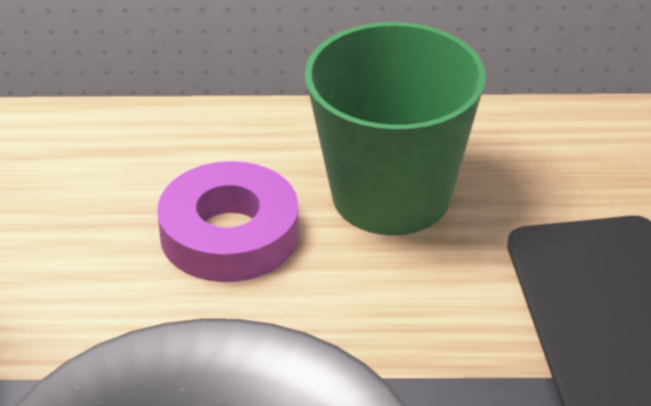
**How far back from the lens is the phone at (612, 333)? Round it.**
72 cm.

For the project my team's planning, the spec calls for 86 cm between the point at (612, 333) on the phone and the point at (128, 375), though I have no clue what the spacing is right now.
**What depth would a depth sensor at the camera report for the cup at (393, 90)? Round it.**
81 cm.

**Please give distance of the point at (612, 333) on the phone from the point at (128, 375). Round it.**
22 cm.

